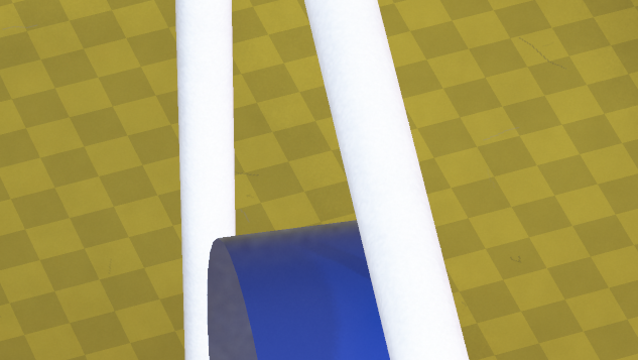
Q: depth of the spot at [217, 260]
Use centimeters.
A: Roughly 66.1 centimeters from the viewpoint.
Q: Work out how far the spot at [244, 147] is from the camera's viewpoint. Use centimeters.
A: About 217.6 centimeters.
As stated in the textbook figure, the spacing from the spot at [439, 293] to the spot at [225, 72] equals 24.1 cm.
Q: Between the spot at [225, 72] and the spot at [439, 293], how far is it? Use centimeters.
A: 24.1 centimeters
